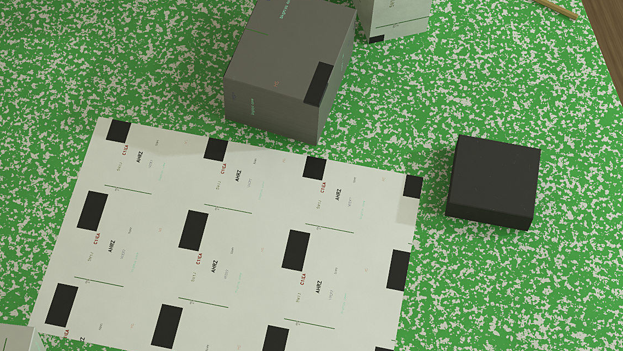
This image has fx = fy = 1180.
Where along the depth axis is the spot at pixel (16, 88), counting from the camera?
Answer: 107 cm.
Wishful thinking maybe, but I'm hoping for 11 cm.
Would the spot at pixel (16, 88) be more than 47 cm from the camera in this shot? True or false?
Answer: True.
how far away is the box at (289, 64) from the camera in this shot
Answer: 101 cm.
